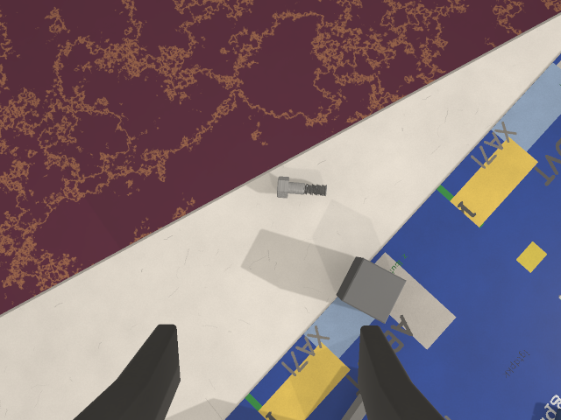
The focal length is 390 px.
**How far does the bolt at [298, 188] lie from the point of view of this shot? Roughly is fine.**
10 inches.

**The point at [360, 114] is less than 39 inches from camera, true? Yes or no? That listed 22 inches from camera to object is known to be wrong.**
No.

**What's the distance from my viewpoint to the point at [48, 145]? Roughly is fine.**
47 inches.

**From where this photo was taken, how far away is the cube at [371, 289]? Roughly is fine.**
9 inches.

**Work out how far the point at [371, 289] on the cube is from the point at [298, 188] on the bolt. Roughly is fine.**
3 inches.

